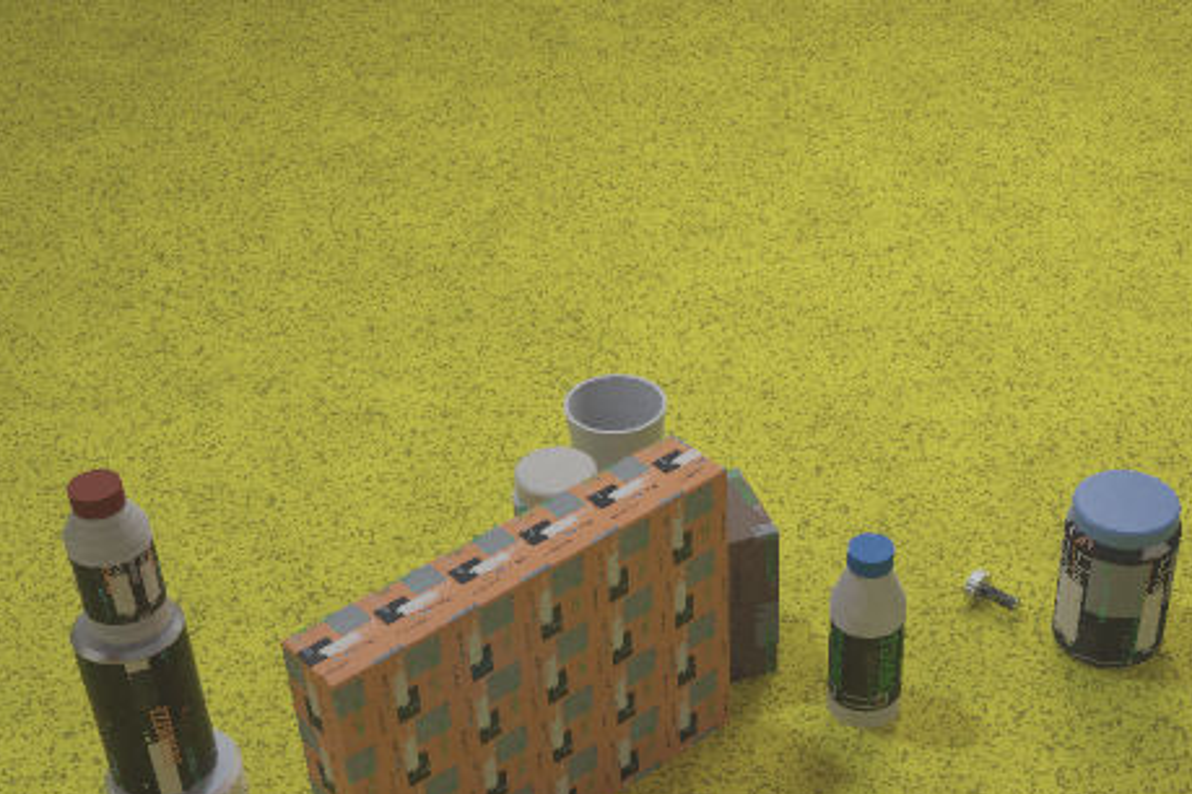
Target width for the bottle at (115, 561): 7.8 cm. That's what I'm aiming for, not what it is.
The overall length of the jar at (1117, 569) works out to 13.5 cm.
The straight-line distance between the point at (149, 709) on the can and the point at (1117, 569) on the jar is 62 cm.
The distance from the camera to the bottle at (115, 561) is 112.7 cm.
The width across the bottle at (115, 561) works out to 4.5 cm.
